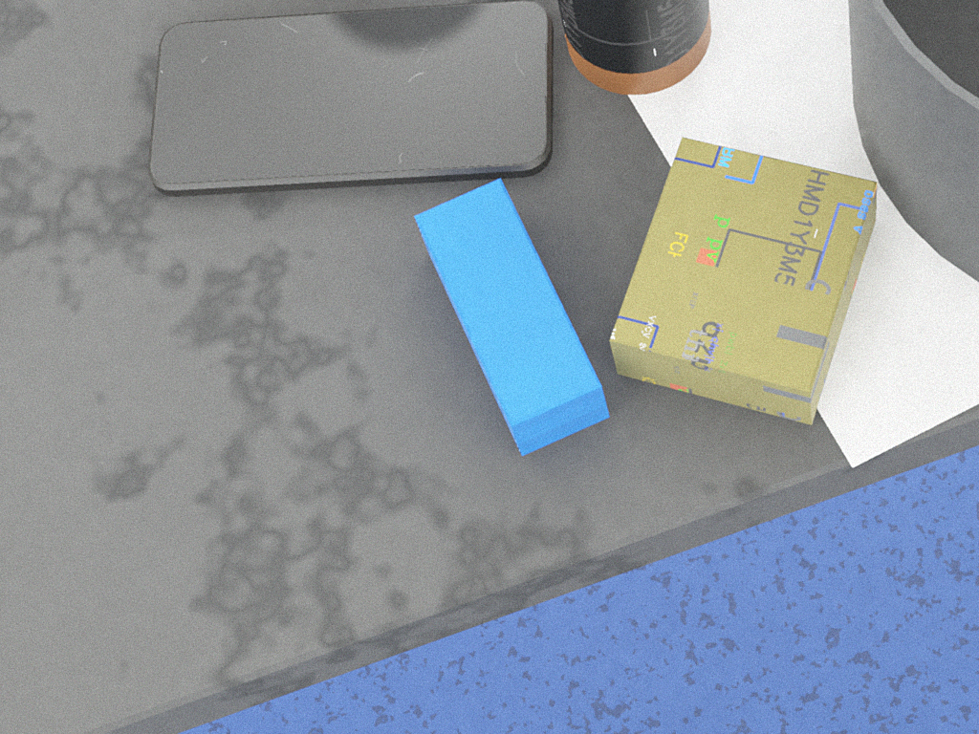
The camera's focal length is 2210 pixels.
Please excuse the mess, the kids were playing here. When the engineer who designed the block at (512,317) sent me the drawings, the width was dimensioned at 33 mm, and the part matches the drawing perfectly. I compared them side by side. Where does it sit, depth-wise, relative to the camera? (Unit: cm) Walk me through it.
Real size = 3.3 cm (as stated)
Edge pixels: (468, 336), (556, 296)
Apparent size = √((556 - 468)² + (336 - 296)²) = 97 px
Distance from the camera = focal length · real size / apparent size = 2210 · 3.3 / 97 = 75.2 cm
